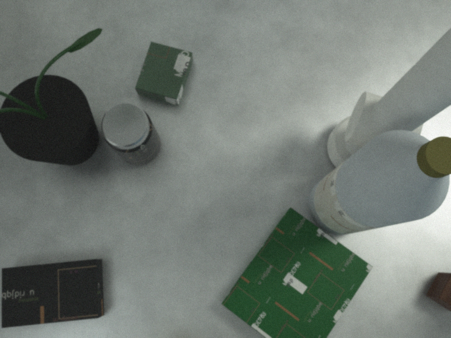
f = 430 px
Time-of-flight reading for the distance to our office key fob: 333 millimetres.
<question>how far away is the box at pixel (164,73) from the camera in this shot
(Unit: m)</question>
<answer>around 0.647 meters</answer>
